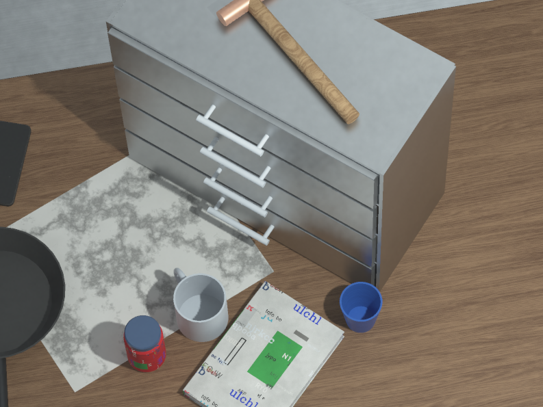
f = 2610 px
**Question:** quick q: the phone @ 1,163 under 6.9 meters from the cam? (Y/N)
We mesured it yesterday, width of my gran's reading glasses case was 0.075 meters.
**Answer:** Y.

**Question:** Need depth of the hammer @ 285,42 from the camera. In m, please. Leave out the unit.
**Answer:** 4.04

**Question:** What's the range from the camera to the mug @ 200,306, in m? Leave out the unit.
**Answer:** 4.41

